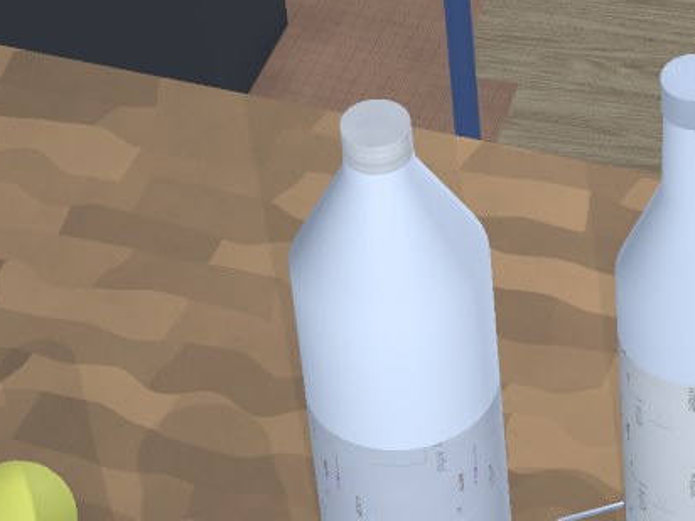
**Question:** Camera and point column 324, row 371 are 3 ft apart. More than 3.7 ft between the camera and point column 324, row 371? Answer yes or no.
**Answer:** No

